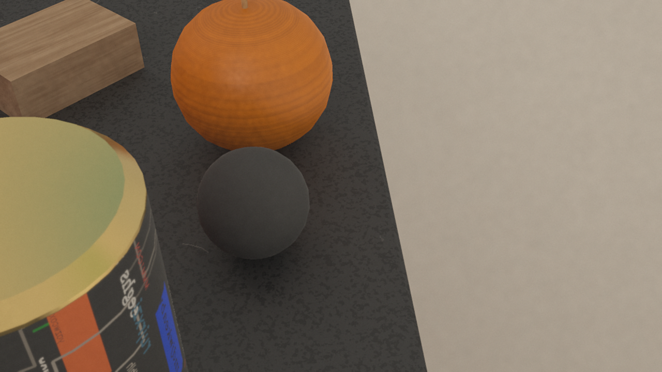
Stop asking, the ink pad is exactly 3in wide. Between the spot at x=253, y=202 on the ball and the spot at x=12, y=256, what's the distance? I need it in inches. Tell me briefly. It's about 5.2in.
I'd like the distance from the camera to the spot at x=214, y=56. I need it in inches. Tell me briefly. I'd estimate 13in.
